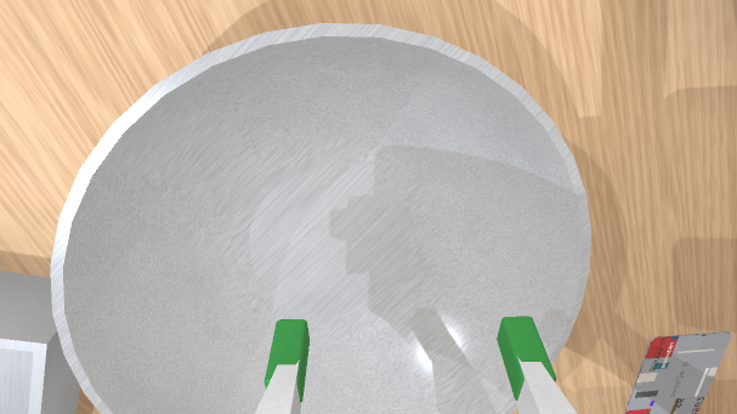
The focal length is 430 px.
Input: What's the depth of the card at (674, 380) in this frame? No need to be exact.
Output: 0.26 metres.
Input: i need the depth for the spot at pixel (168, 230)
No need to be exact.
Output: 0.15 metres.
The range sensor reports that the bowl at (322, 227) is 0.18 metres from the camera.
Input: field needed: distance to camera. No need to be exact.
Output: 0.18 metres.
